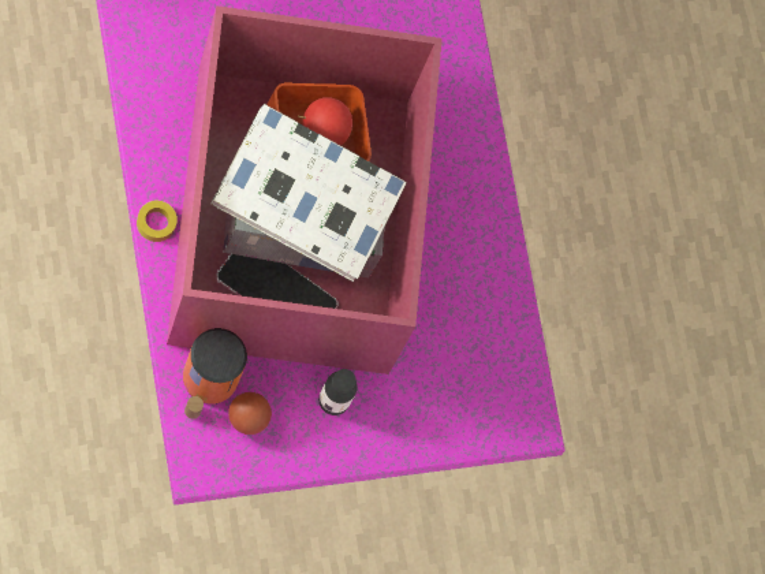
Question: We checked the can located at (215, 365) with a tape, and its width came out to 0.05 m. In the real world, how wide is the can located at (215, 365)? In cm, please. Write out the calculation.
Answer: Real span = 5.0 cm (given)
No estimate is needed, so the answer is 5.0 cm.
